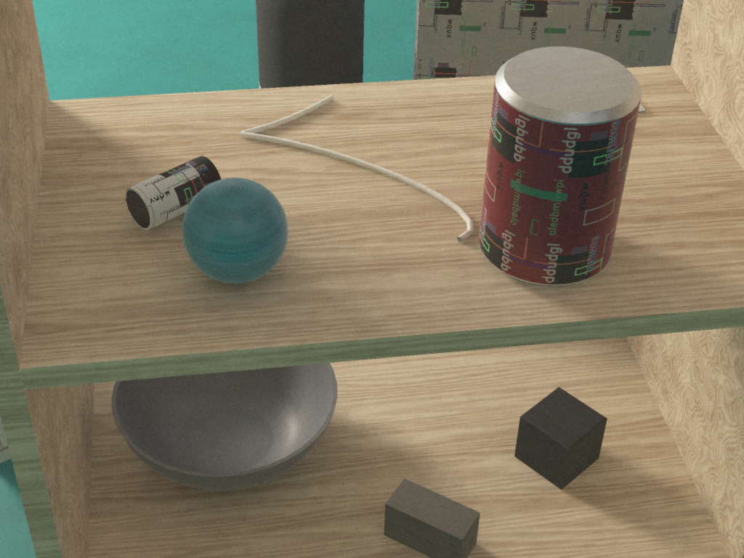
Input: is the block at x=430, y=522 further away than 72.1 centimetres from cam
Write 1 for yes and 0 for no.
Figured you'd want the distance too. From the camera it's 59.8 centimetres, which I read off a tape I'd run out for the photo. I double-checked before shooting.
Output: 0
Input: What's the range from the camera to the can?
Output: 45.2 centimetres
